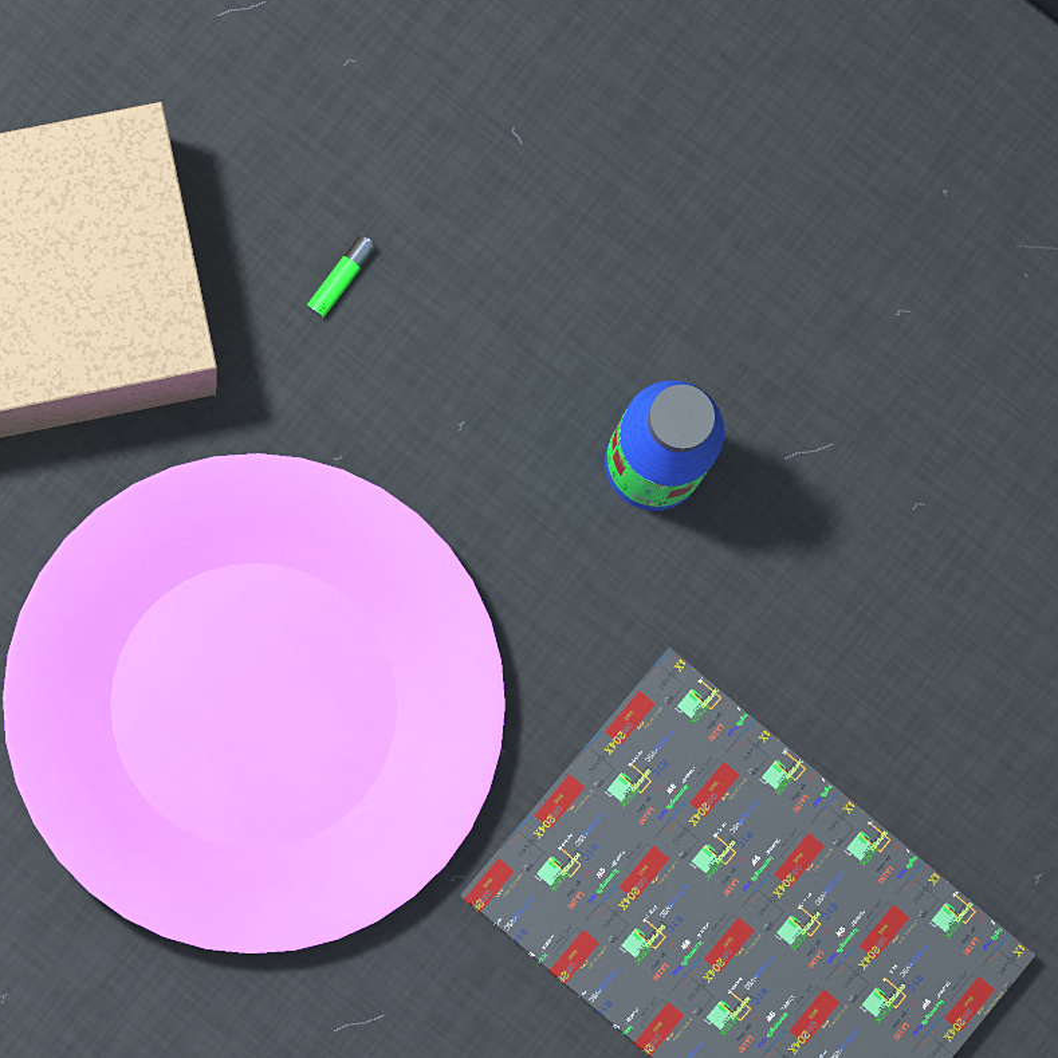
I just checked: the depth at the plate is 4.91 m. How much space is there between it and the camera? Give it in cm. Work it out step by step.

Depth ≈ 491.0 cm (as stated)
Answer: 491.0 cm
